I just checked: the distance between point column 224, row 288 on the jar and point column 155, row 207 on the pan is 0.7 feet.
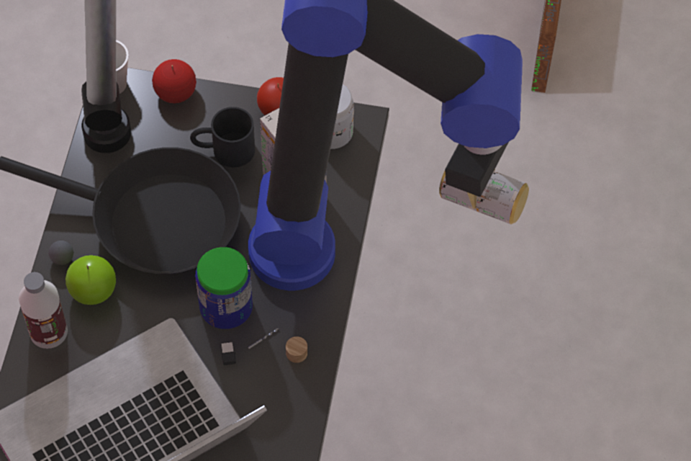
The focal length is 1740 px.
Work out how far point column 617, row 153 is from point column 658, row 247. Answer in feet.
0.6 feet
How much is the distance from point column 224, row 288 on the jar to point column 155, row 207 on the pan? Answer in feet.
0.7 feet
